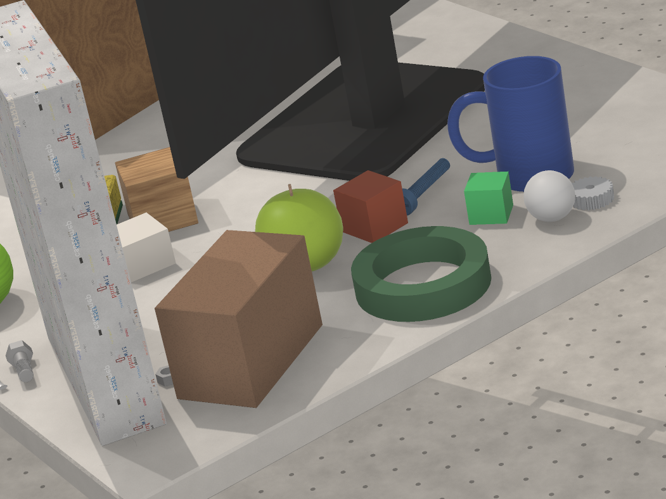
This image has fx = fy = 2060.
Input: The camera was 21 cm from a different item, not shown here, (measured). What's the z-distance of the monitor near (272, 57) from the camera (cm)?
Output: 181 cm
